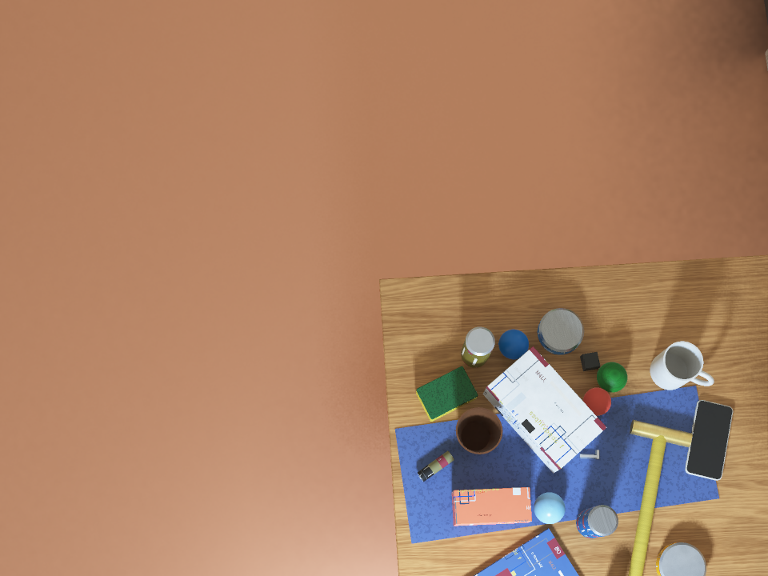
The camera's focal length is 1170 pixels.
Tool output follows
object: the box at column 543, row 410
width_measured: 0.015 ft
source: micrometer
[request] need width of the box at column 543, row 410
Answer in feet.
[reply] I think there's been a mix-up: it looks like 0.4 ft, not 0.015 ft.
